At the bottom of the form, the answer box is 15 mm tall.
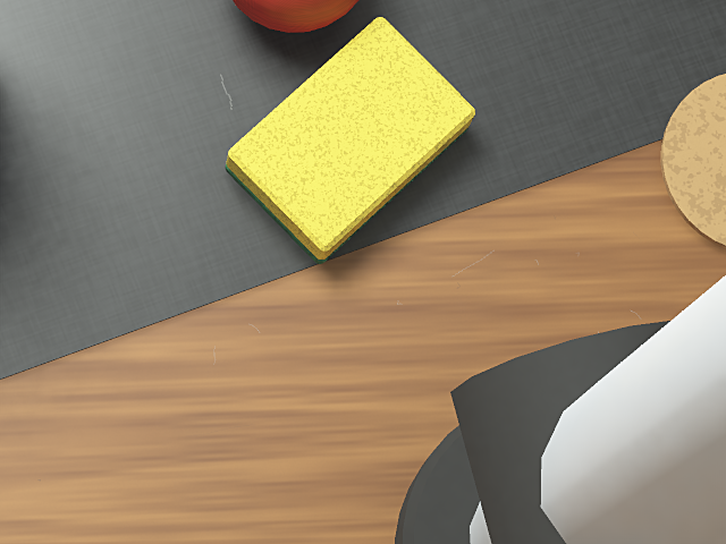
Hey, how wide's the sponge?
62 mm

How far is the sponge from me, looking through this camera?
1156 mm

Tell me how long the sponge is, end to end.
96 mm

